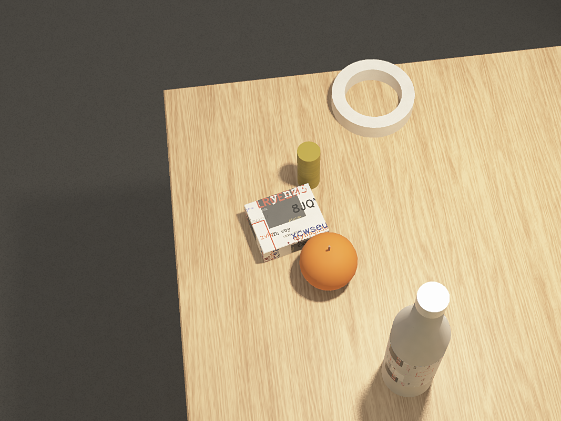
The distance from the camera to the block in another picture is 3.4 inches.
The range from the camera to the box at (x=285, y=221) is 42.2 inches.
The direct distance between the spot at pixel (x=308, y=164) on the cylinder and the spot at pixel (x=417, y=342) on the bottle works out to 11.7 inches.
